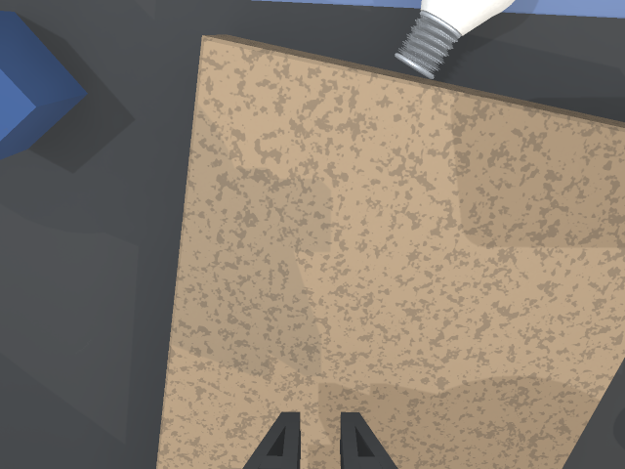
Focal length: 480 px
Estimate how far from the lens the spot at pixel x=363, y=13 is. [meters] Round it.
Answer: Roughly 0.13m from the viewpoint.
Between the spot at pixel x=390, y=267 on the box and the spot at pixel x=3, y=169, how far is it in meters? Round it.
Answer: Approximately 0.12m.
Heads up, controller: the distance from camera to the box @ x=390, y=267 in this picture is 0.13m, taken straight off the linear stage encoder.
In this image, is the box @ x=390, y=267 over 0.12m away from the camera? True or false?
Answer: true
